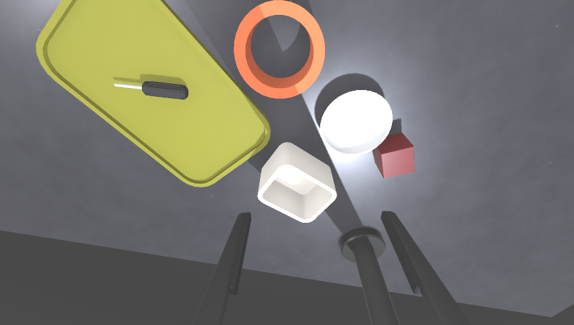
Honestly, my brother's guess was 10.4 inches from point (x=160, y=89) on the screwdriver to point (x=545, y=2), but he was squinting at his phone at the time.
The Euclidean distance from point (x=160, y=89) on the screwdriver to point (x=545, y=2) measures 18.7 inches.
